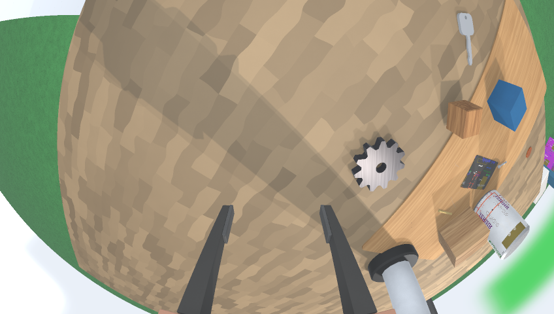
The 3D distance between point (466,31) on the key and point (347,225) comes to 27 cm.
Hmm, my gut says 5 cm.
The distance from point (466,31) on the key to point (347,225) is 27 cm.
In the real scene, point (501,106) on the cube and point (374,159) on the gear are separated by 18 cm, point to point.
